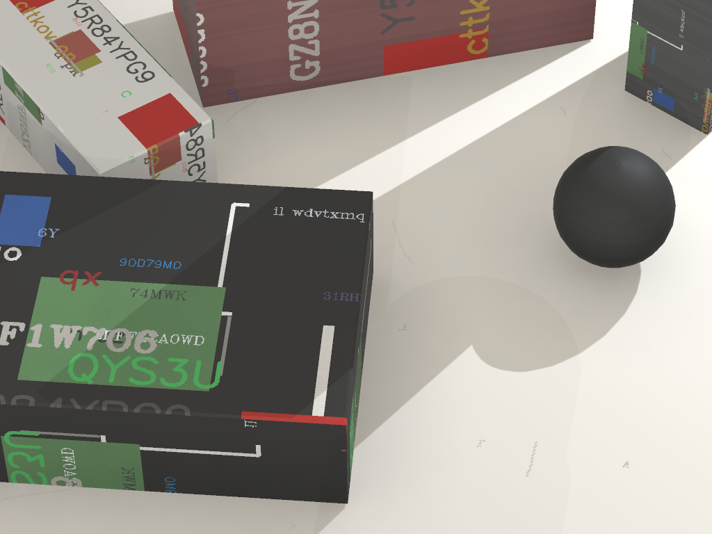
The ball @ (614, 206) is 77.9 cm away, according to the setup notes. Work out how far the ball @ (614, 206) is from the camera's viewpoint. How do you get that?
Distance from the camera: about 77.9 cm (from the question)
Answer: 77.9 cm
